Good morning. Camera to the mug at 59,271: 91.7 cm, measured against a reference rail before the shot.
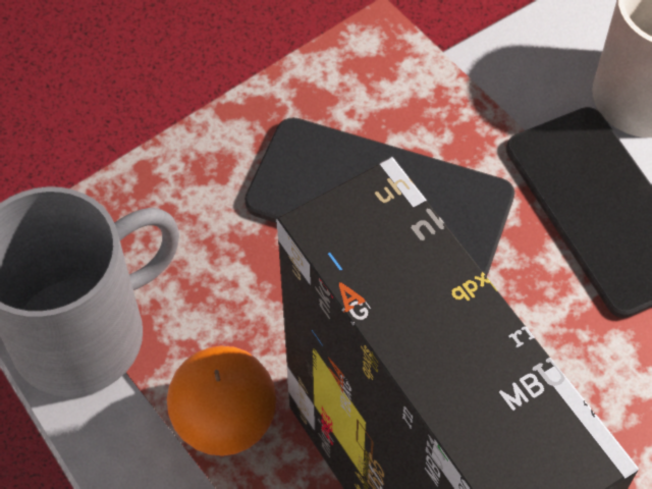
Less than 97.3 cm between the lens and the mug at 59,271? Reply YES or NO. YES
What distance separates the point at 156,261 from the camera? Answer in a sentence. It's 89.7 cm away.
